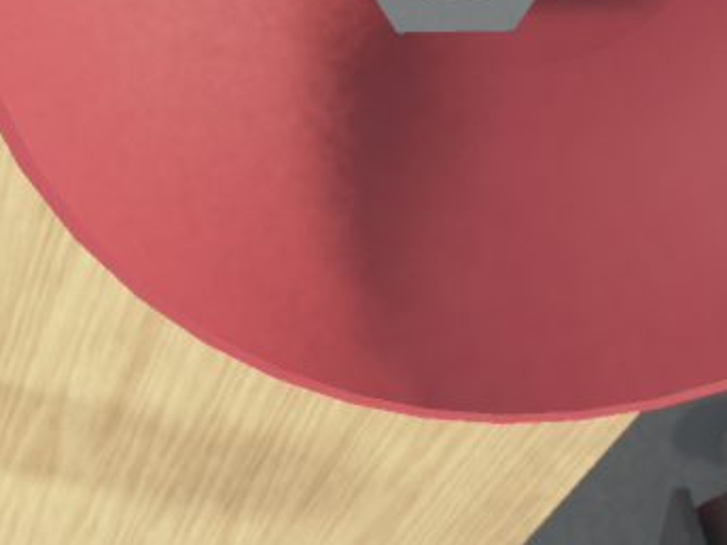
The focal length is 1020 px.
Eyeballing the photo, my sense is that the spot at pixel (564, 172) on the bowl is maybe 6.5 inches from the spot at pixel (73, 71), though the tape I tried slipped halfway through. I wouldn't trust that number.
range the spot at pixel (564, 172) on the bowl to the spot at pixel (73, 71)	4.3 inches
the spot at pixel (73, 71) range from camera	7.1 inches
